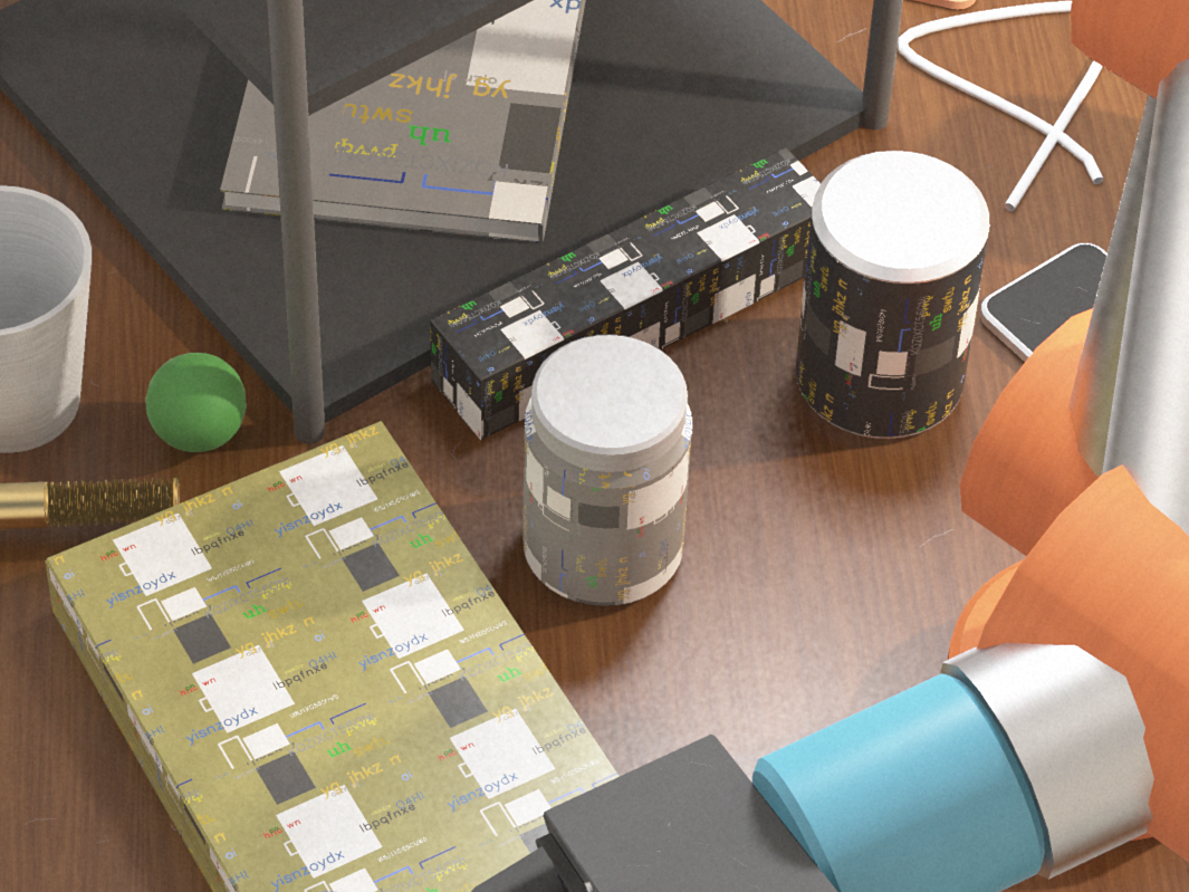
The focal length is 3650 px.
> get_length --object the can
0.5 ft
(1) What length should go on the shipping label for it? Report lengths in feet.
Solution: 0.5 ft
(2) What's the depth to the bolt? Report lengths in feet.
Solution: ~6 ft
